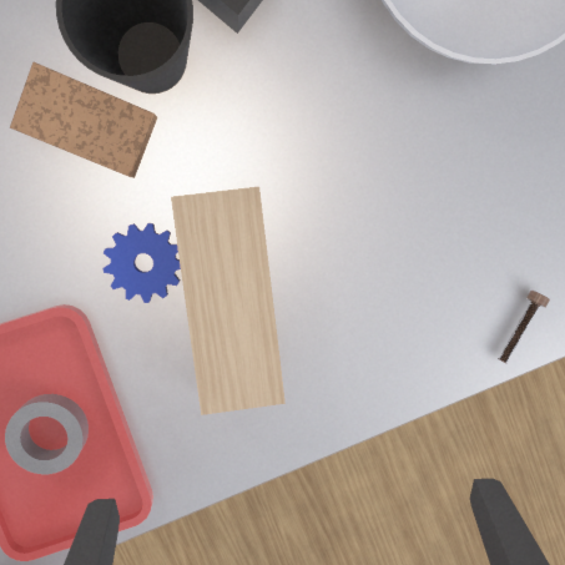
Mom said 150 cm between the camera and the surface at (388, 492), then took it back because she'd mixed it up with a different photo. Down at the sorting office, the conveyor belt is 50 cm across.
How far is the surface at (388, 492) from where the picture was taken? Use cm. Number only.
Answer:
119
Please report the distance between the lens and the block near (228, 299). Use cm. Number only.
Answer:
42
